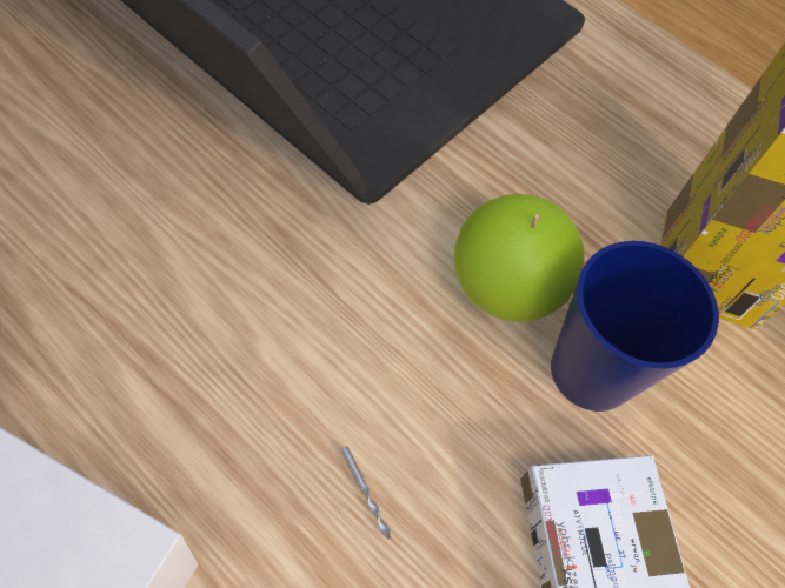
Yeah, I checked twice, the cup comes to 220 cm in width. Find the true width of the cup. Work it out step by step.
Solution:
220 cm can't be right, so I'll go by the picture.
Distance from the camera ~ 45.9 cm
Edges: (551, 363), (699, 273)
Apparent size = sqrt((699 - 551)**2 + (363 - 273)**2) = 173 px
Focal length ~ 840 px
True size = distance from the camera * apparent size / focal length = 45.9 * 173 / 840 = 9.5 cm
